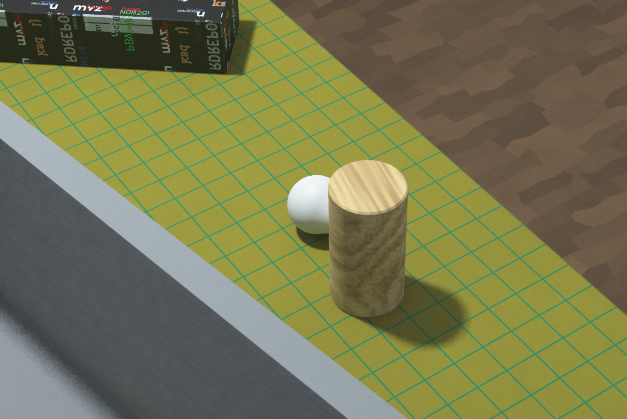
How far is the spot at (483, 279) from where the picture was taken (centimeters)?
60.6

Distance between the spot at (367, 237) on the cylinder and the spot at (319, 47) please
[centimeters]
20.7

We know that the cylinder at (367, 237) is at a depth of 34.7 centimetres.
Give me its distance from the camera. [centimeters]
34.7

